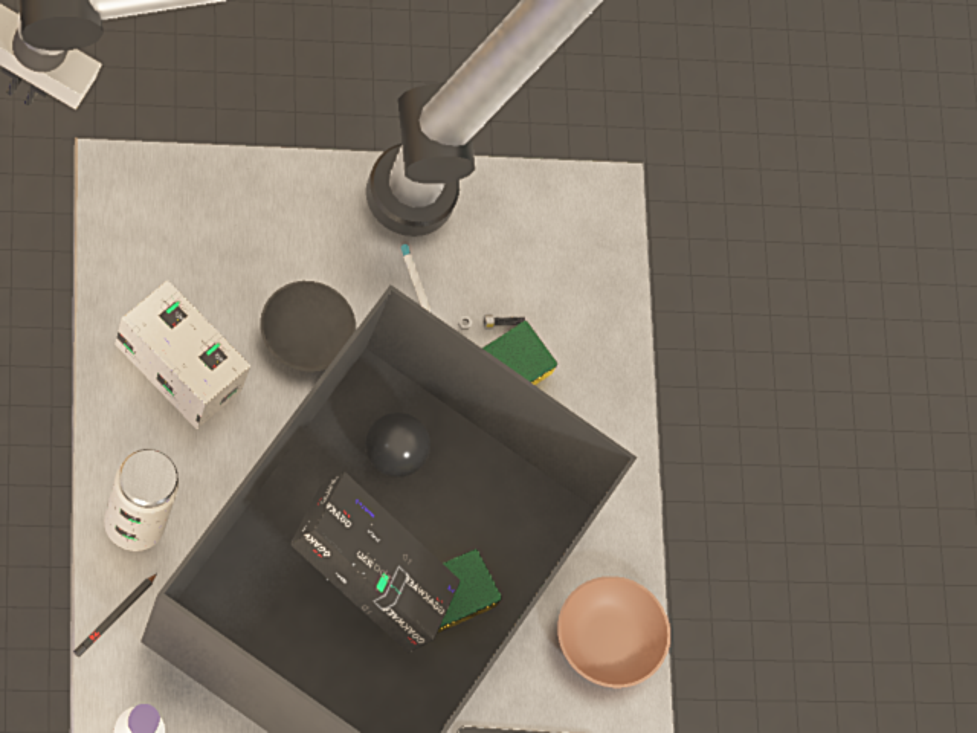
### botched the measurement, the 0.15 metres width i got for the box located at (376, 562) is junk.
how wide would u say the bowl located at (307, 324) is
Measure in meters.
About 0.09 metres.

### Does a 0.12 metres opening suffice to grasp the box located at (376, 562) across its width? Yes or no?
yes

